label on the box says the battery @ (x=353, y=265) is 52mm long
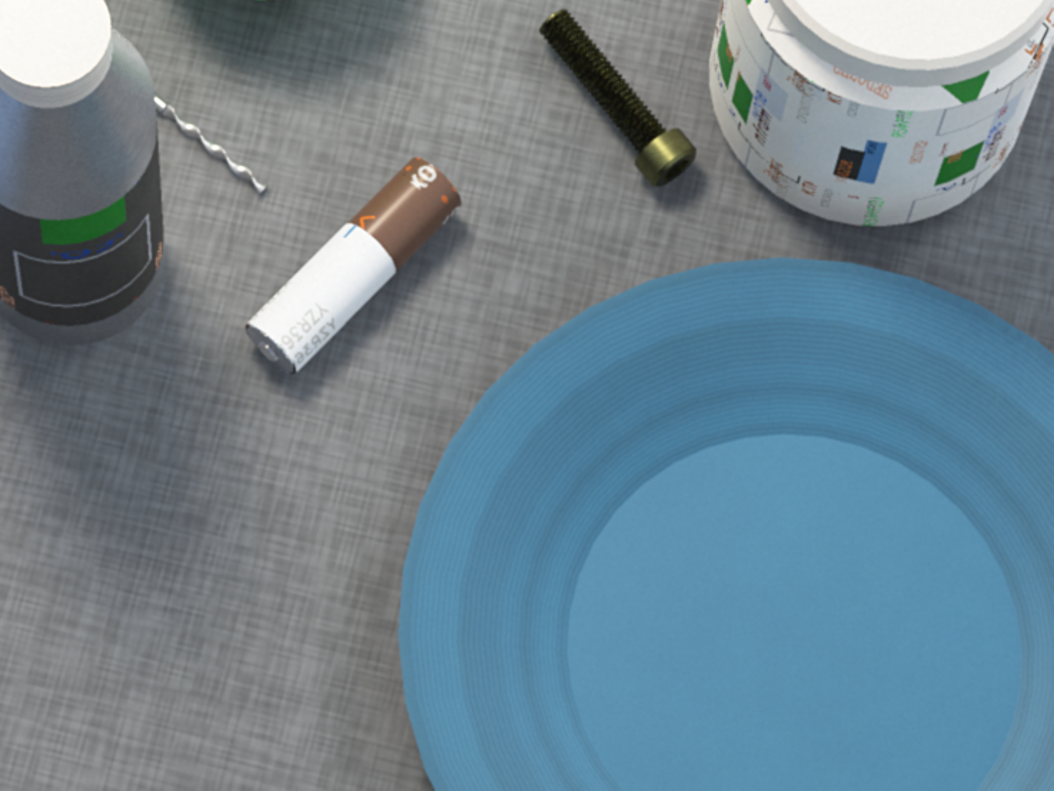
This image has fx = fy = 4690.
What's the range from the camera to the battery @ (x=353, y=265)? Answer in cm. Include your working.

Actual size = 5.2 cm (from the question)
Endpoints: (264, 354), (444, 174)
Size in the image = √((444 − 264)² + (354 − 174)²) = 255 px
Depth = focal length × actual size ÷ size in the image = 4690 × 5.2 ÷ 255 = 95.6 cm
